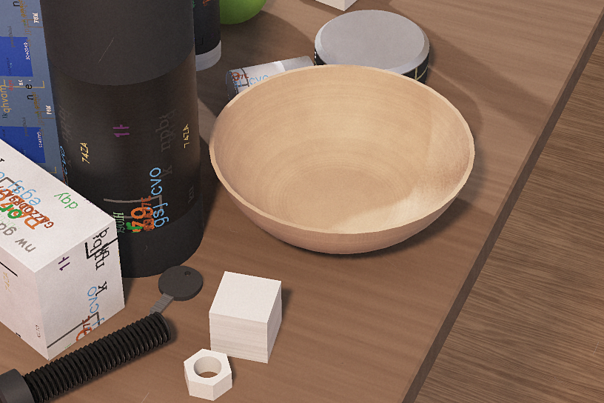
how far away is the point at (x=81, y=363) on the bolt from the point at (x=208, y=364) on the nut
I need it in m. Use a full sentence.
The vector from the point at (x=208, y=364) on the nut to the point at (x=81, y=363) on the bolt has a length of 0.076 m.

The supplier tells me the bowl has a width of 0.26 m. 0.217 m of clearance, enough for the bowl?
No.

